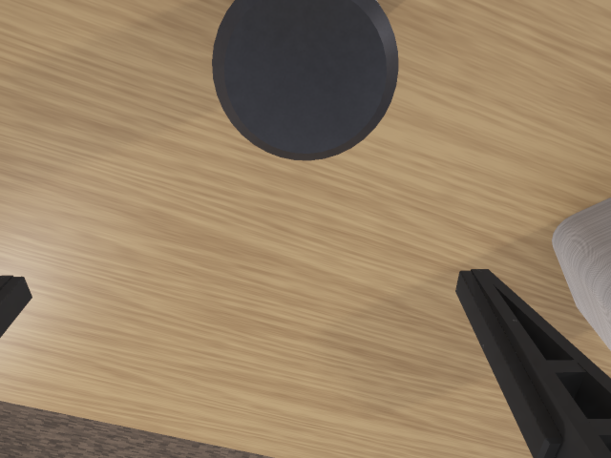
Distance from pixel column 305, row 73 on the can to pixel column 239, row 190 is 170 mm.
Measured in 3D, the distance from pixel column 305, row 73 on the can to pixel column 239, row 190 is 170 mm.
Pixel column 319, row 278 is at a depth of 321 mm.
